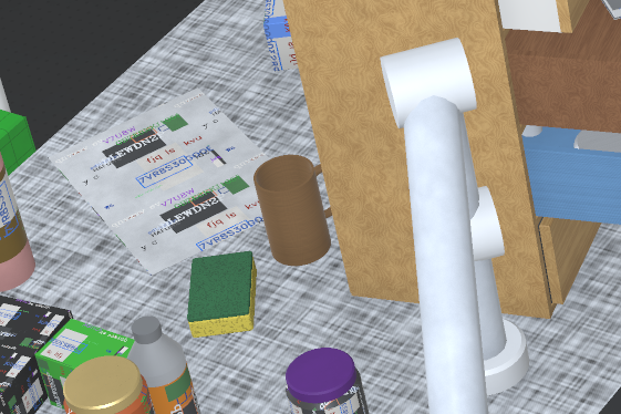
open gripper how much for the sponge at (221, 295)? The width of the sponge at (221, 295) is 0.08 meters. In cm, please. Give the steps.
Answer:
Actual size = 8.0 cm (your figure)
No estimate is needed, so the answer is 8.0 cm.
